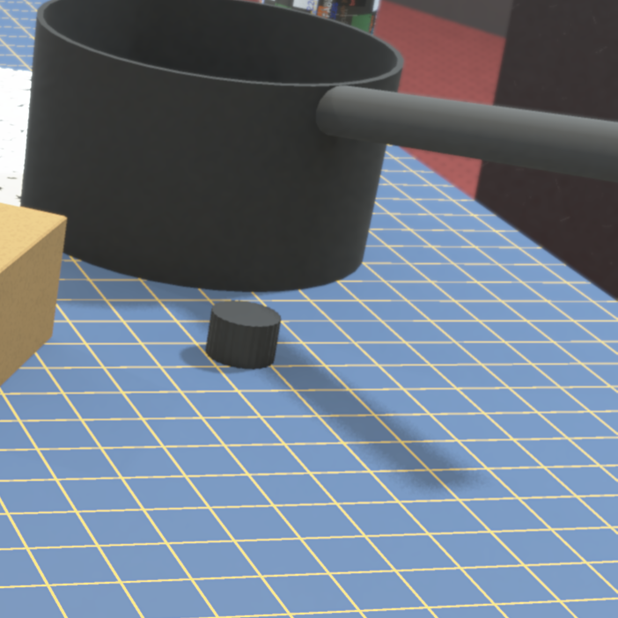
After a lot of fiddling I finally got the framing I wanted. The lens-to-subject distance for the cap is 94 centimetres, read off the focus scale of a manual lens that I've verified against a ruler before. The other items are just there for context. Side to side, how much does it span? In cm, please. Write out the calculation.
Depth = 94.0 cm (given)
Edge pixels: (209, 329), (277, 340)
Apparent span = √((277 − 209)² + (340 − 329)²) = 69 px
Focal length ≈ 2040 px
Real span = depth × apparent span / focal length = 94.0 × 69 / 2040 = 3.2 cm
